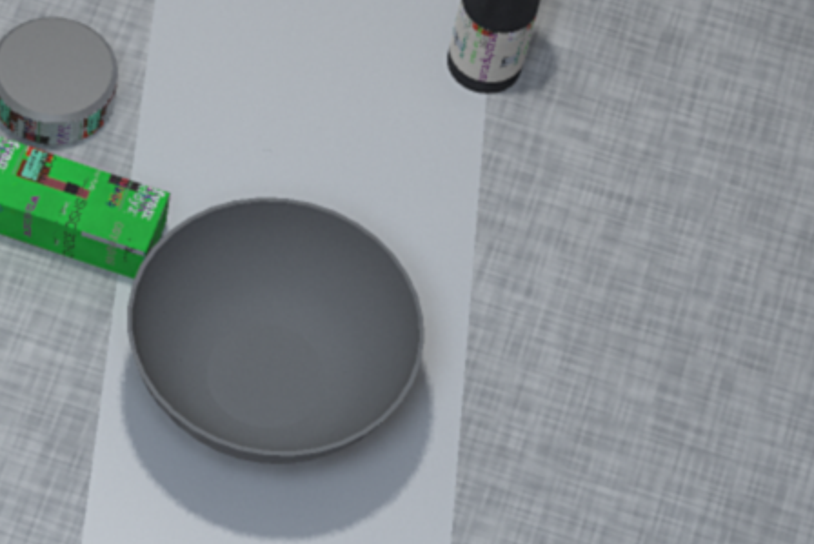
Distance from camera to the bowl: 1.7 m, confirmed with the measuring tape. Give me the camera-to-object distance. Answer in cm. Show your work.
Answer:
Distance from the camera ≈ 170.0 cm, as given
So the depth is 170.0 cm.
